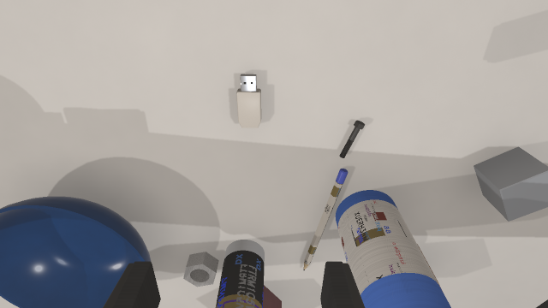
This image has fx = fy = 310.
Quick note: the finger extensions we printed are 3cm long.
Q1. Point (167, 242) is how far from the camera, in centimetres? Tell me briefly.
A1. Roughly 32cm from the viewpoint.

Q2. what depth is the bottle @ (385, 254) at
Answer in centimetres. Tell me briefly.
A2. It's about 22cm away.

